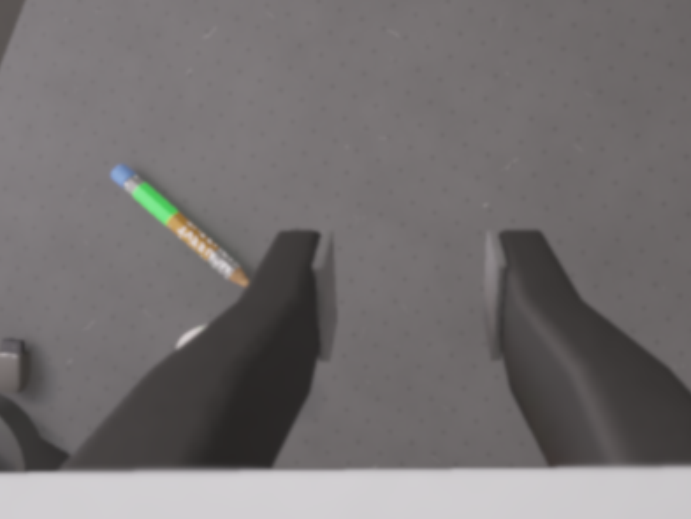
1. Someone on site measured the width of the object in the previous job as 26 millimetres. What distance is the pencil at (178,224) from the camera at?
382 millimetres
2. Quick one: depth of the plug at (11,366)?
417 millimetres
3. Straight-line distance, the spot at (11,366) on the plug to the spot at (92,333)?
50 millimetres
